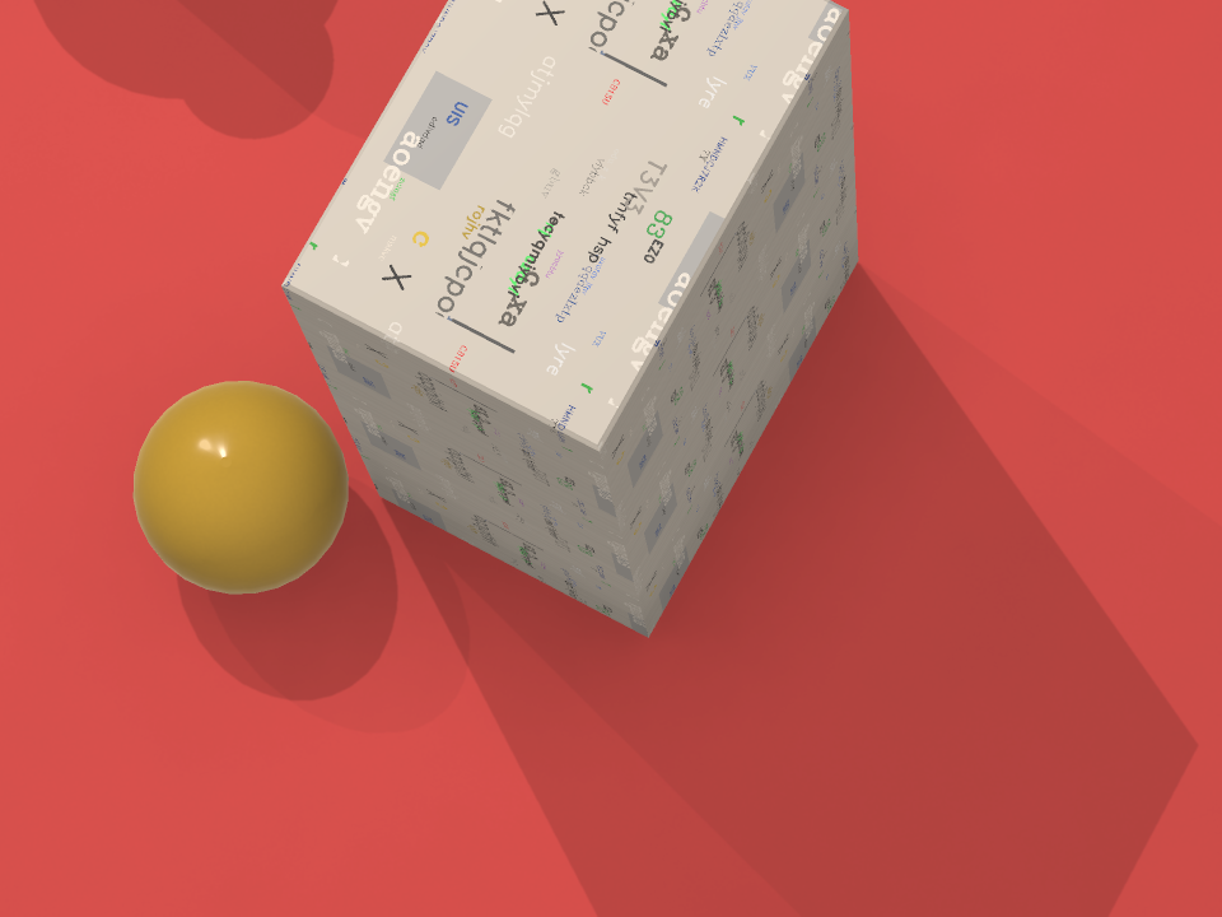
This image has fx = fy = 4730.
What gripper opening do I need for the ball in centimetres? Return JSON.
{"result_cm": 4.2}
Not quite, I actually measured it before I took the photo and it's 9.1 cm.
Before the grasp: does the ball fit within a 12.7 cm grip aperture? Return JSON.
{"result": true}
